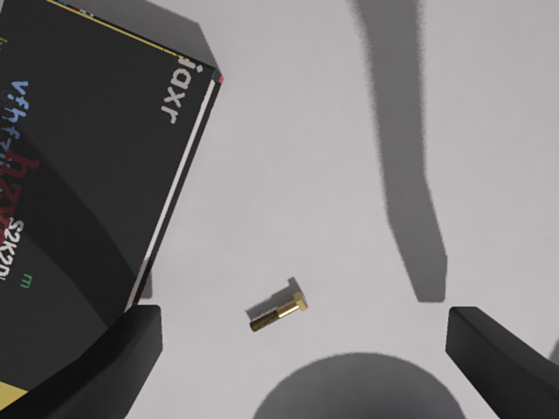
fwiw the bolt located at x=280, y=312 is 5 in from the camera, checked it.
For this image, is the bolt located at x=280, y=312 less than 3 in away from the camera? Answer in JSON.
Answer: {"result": false}
